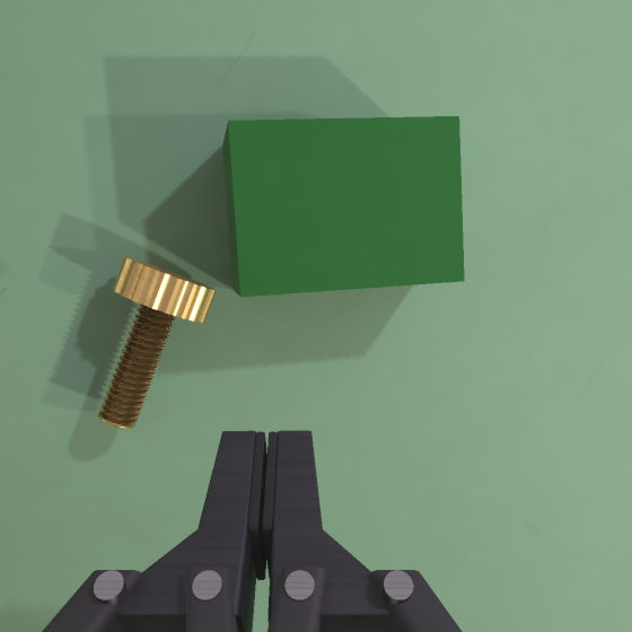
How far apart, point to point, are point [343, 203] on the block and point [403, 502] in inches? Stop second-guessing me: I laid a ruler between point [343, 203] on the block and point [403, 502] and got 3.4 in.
3.4 in.
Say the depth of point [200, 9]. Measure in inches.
5.8 in.
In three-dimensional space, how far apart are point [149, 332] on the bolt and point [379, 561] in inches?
3.5 in.
